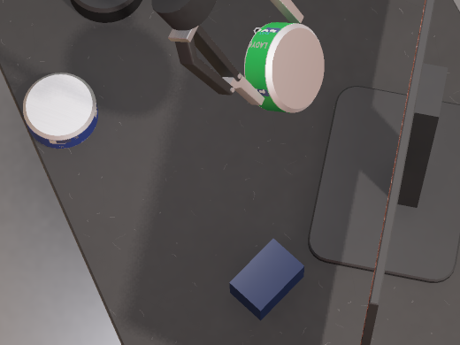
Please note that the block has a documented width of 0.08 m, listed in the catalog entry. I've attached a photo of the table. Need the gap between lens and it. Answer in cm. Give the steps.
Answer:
Real size ≈ 8.0 cm (your figure)
Edge pixels: (243, 303), (290, 254)
Size in pixels = √((290 - 243)² + (303 - 254)²) = 68 px
Focal length ≈ 1710 px
Distance = focal length · real size / size in pixels = 1710 · 8.0 / 68 = 201.2 cm
